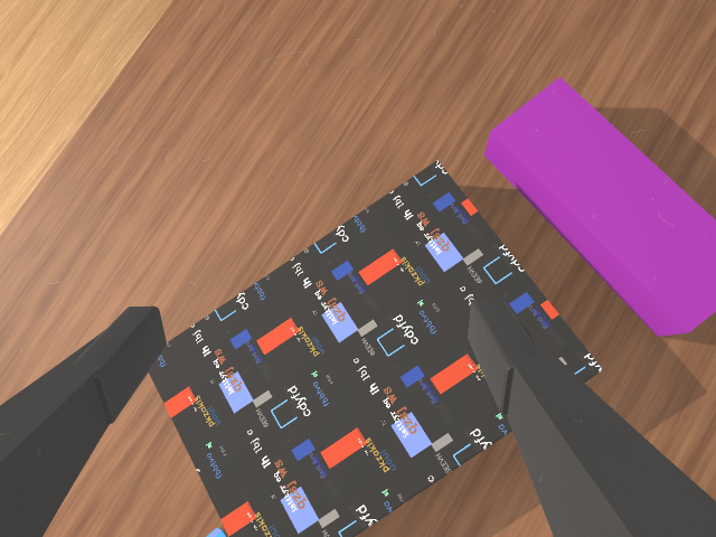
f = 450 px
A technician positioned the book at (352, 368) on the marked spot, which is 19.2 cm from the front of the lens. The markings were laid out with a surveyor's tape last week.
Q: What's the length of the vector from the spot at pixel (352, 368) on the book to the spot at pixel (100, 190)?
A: 18.1 cm
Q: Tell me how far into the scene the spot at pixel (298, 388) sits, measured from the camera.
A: 19.4 cm
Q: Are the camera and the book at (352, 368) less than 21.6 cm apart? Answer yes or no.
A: yes
